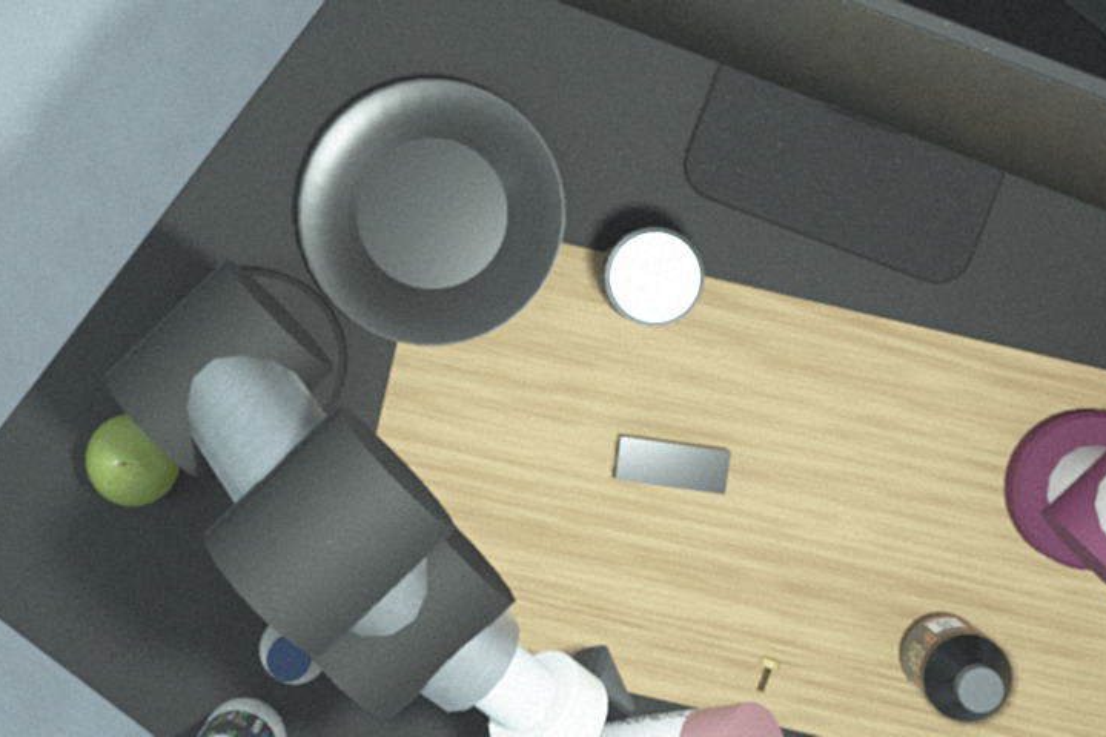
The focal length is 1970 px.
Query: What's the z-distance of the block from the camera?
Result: Roughly 140 cm.
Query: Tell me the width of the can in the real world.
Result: Roughly 7 cm.
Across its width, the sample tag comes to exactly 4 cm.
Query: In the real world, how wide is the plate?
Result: Roughly 19 cm.
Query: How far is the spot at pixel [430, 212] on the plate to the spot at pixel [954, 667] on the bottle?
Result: Roughly 49 cm.
